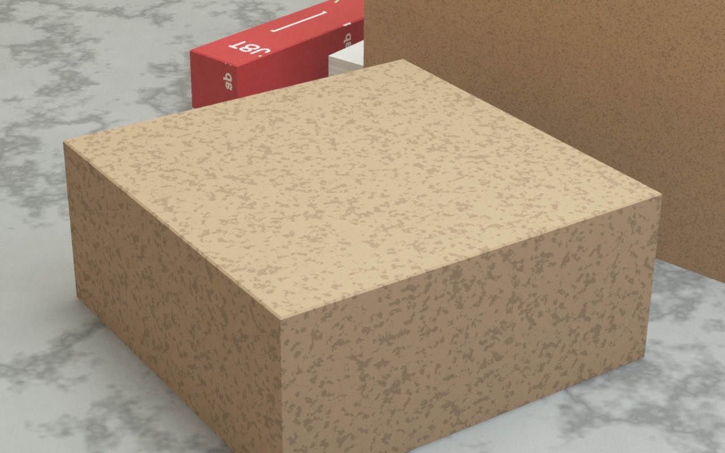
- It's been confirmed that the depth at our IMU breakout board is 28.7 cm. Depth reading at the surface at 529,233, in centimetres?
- 61.6 cm.
